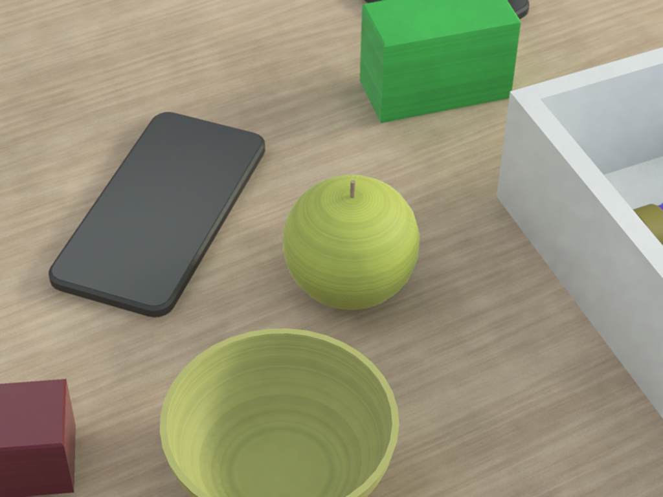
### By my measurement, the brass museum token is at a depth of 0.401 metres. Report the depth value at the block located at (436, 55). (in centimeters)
About 79.6cm

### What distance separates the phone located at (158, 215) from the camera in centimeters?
About 75.6cm

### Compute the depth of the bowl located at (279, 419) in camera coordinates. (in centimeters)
About 66.7cm

